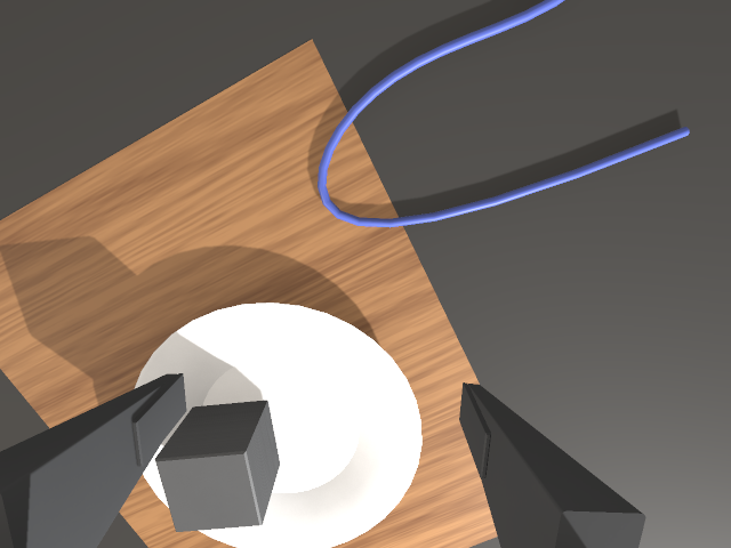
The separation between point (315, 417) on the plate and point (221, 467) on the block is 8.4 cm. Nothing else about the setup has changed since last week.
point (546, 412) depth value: 32.5 cm
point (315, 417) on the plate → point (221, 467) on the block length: 8.4 cm
